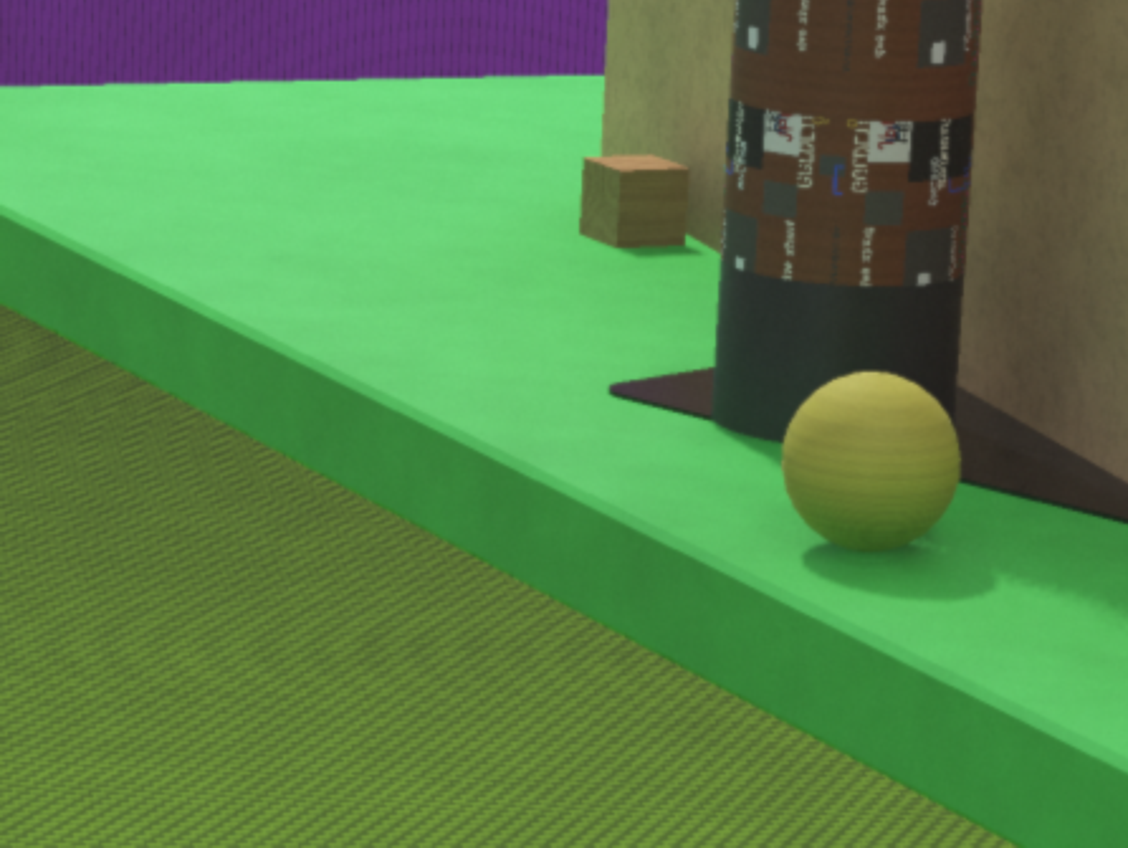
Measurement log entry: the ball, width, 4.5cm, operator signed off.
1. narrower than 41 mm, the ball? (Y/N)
N
